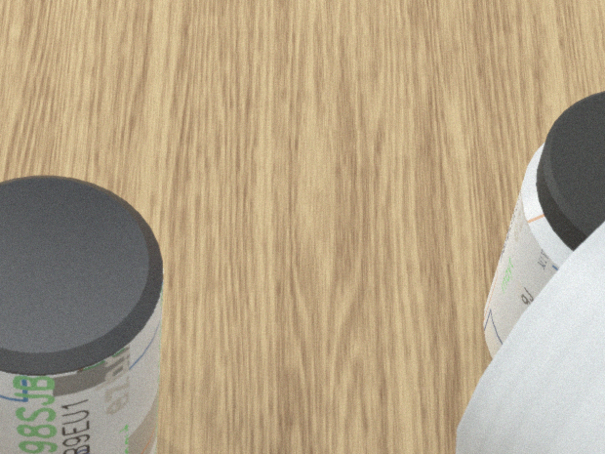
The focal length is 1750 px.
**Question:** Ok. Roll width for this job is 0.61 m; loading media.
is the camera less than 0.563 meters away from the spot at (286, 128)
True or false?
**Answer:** False

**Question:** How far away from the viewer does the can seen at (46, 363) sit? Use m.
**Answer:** ~0.462 meters

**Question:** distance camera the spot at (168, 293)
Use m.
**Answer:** ~0.622 meters

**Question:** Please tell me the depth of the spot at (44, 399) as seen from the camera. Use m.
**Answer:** ~0.473 meters

